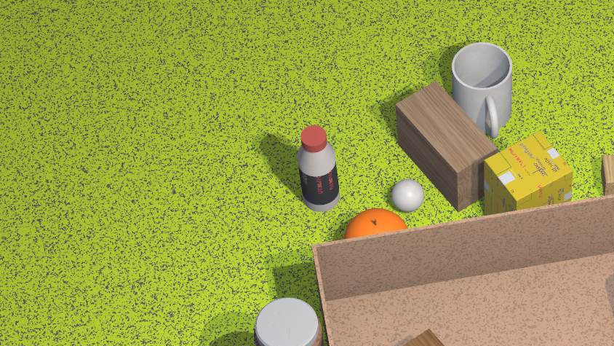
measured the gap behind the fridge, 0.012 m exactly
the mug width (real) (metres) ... 0.07
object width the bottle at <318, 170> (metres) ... 0.04
